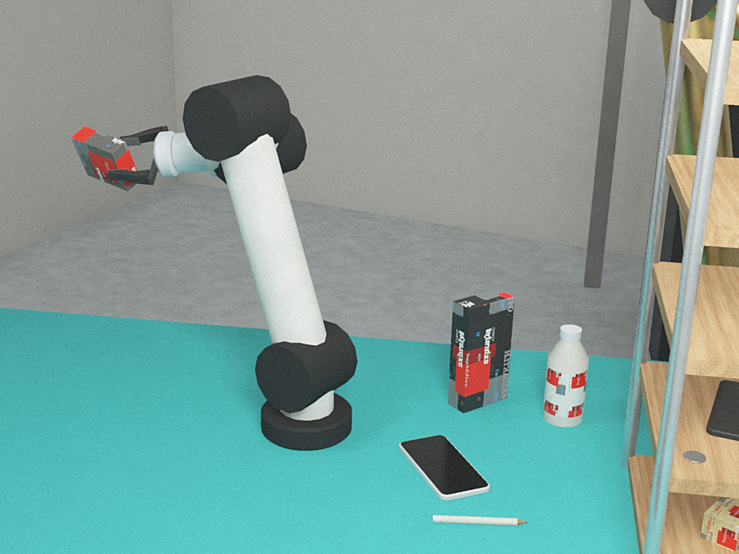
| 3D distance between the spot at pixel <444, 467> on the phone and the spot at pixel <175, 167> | 1.9ft. |
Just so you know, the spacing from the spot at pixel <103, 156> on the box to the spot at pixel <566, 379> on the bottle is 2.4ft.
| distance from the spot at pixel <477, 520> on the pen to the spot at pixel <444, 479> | 0.3ft. |
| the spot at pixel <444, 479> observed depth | 4.6ft. |
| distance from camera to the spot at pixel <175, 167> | 5.1ft. |
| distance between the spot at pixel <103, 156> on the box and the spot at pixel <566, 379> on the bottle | 2.4ft. |
